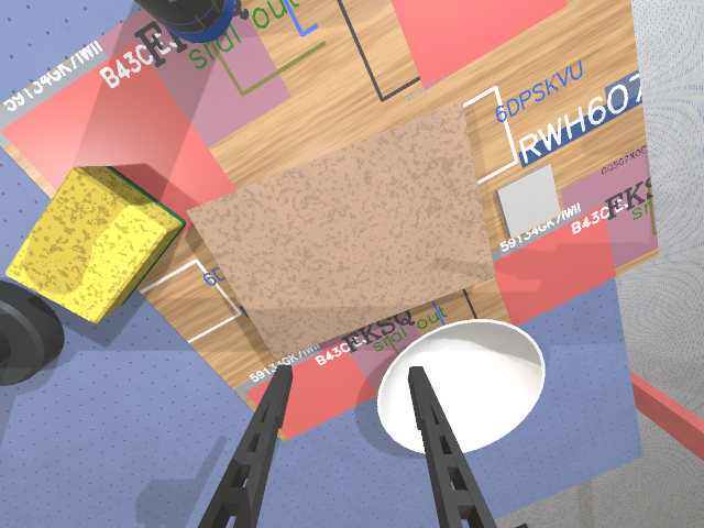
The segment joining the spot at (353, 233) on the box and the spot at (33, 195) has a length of 235 millimeters.
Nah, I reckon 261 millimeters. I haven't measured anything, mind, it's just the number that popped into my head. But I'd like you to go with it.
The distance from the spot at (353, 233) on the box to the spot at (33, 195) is 235 millimeters.
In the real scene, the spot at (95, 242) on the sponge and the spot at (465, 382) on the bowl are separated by 345 millimeters, point to point.
